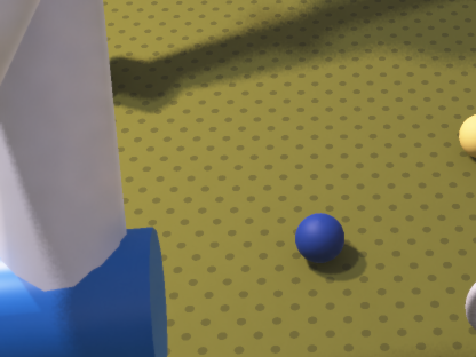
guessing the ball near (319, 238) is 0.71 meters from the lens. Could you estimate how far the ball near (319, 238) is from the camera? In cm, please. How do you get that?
Actual span ≈ 3.8 cm
Endpoints: (295, 238), (343, 238)
Span in the image = 343 − 295 = 48 px
Focal length ≈ 1060 px
Depth = focal length × actual span / span in the image = 1060 × 3.8 / 48 = 83.9 cm
